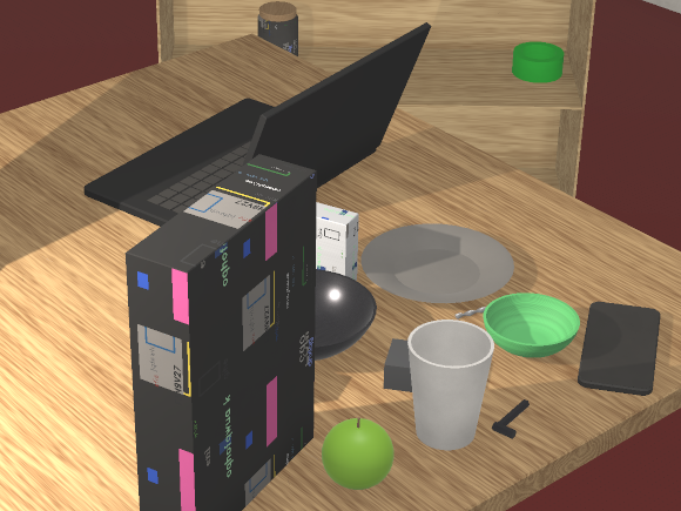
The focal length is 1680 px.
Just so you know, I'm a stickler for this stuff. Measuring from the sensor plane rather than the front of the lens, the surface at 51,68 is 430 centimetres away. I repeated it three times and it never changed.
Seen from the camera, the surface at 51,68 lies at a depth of 430 centimetres.
